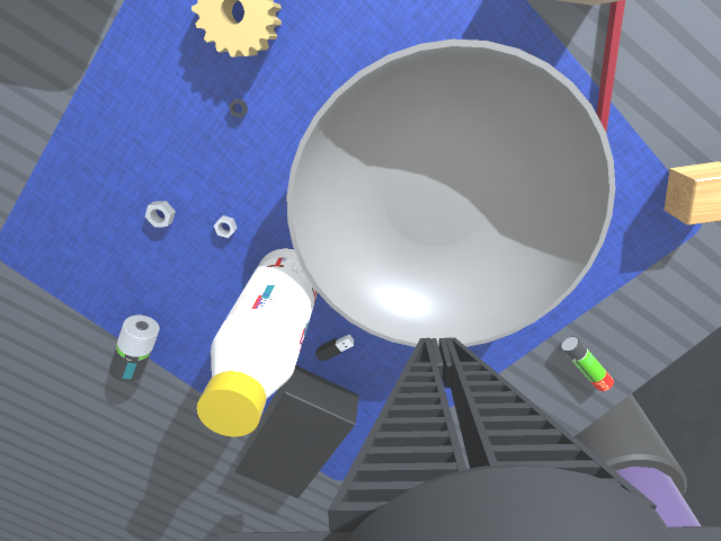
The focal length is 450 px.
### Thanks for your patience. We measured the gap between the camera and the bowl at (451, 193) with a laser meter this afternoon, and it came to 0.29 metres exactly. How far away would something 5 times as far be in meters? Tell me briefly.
It works out to 1.45 metres.

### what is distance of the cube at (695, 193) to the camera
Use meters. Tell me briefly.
The camera is separated from the cube at (695, 193) by 0.256 metres.

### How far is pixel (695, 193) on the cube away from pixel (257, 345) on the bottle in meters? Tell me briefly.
Going straight from pixel (695, 193) on the cube to pixel (257, 345) on the bottle covers 0.259 metres.

